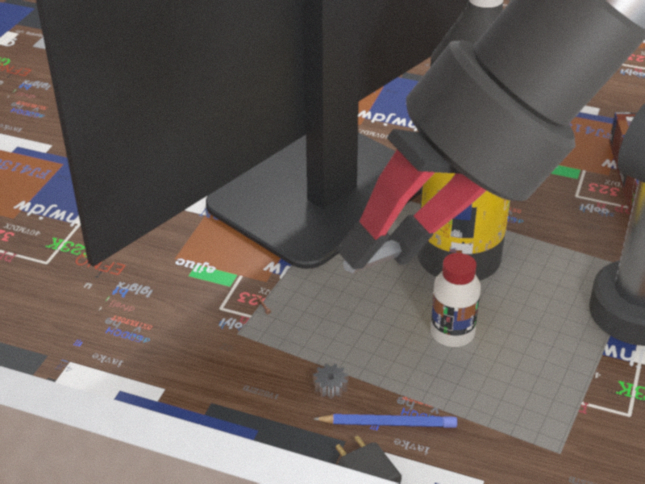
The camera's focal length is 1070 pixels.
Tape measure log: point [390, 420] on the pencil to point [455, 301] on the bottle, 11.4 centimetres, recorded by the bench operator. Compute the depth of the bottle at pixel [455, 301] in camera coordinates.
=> ~88.6 centimetres
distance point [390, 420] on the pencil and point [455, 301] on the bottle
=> 11.4 centimetres
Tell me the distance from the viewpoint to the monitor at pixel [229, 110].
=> ~91.3 centimetres
